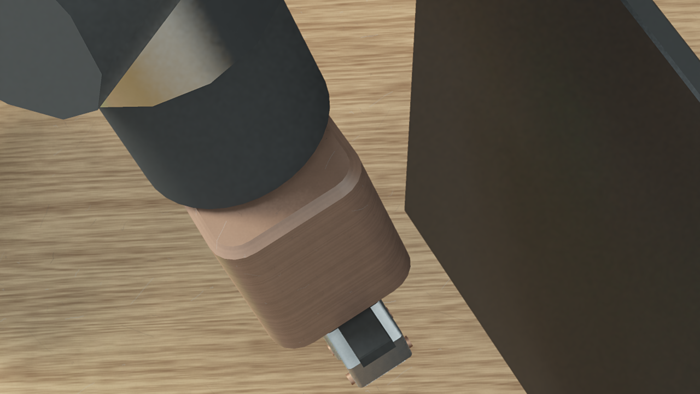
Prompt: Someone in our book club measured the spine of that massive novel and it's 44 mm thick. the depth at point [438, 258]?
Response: 811 mm

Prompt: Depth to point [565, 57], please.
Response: 553 mm

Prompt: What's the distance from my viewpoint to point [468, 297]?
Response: 795 mm

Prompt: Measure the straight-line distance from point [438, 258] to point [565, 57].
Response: 269 mm

